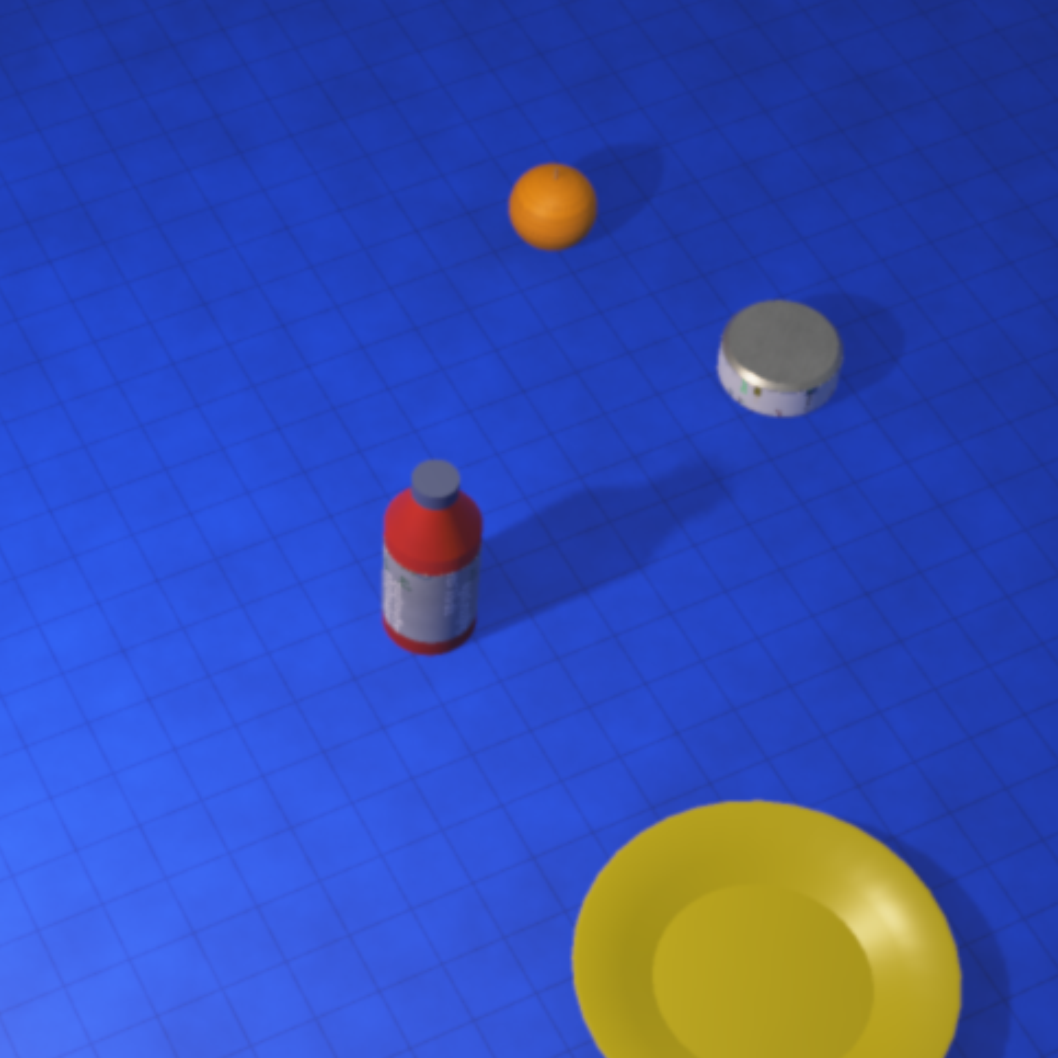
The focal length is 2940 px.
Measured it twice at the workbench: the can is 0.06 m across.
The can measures 0.06 m across.
